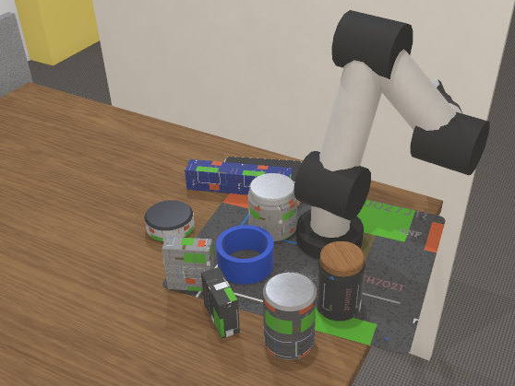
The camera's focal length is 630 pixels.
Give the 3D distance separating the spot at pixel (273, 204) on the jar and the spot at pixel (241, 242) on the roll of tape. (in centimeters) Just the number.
8.9
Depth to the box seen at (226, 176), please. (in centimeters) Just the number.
119.4
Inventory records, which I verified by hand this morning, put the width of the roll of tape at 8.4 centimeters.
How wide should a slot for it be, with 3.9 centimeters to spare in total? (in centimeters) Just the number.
12.3
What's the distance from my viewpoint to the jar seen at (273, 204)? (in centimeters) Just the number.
98.2
